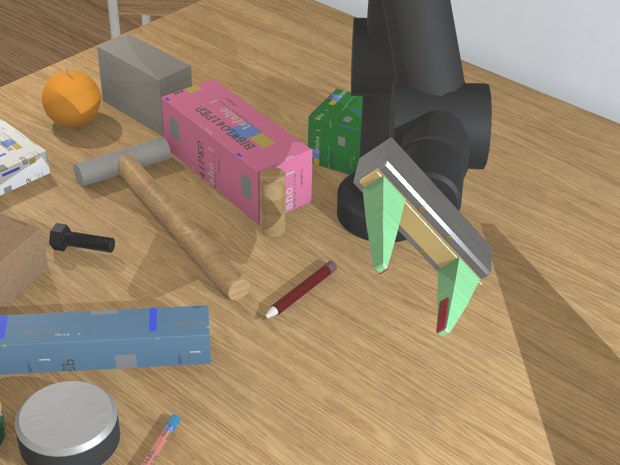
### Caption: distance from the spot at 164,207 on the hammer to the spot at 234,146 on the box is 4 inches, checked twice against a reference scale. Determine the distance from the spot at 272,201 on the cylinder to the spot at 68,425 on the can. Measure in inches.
14

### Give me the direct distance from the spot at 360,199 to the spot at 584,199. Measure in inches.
11

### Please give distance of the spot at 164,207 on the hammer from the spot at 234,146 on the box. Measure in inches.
4

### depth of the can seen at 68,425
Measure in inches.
35

